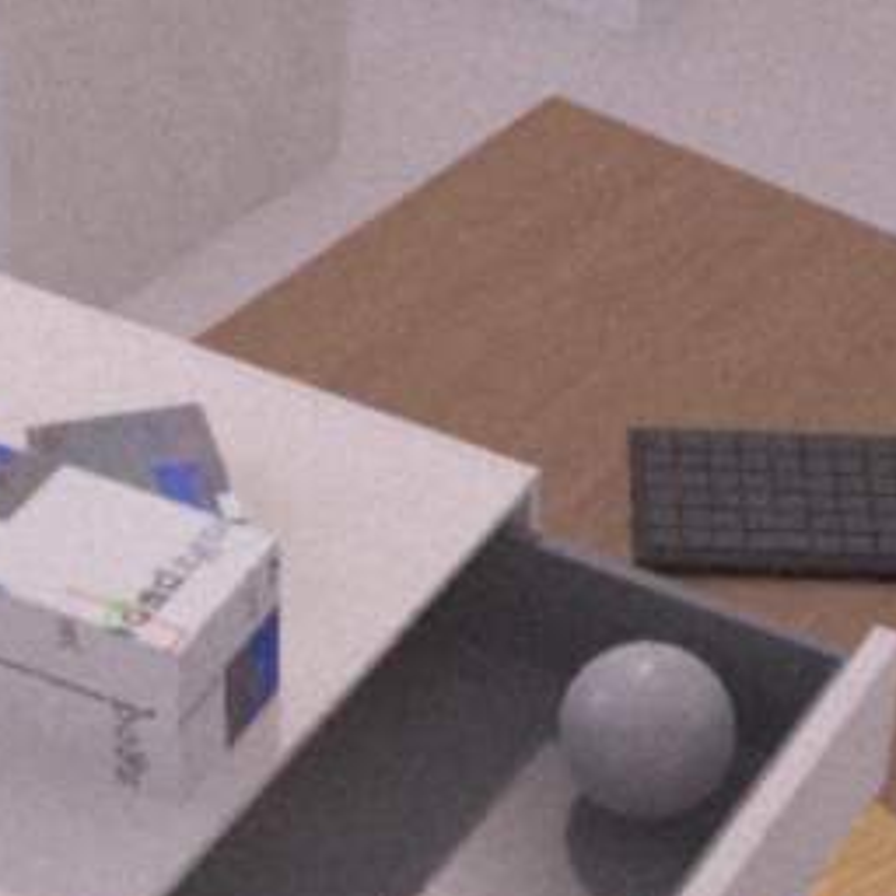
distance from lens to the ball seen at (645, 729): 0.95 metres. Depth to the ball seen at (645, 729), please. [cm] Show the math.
Depth = 95.0 cm (as stated)
Answer: 95.0 cm
